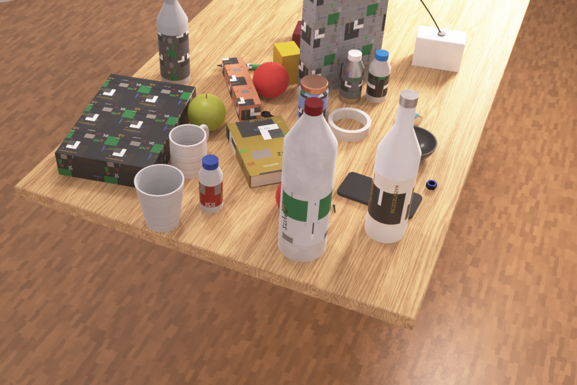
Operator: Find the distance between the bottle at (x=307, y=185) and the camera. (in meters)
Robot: around 1.23 m
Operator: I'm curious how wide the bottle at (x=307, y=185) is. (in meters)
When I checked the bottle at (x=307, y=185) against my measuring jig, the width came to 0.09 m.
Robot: 0.09 m
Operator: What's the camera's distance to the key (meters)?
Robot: around 1.77 m
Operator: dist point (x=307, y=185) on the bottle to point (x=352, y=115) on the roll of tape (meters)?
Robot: around 0.51 m
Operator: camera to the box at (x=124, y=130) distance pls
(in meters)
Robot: around 1.61 m
